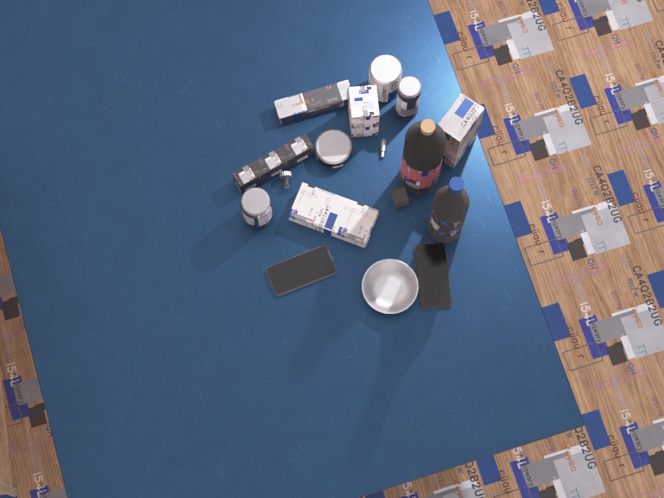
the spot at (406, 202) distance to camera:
2.84 m
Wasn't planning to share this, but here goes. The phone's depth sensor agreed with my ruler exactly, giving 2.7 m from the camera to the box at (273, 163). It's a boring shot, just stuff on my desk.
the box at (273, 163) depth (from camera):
2.7 m
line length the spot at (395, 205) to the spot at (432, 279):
0.18 m
